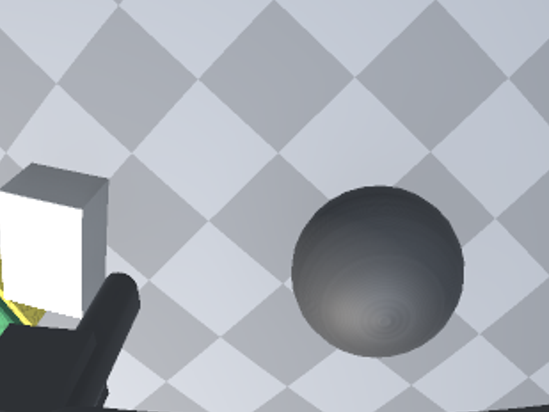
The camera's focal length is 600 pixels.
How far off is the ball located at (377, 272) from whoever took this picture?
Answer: about 0.166 meters
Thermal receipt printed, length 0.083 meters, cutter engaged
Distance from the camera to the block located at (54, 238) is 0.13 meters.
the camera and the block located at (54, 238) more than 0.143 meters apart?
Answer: no
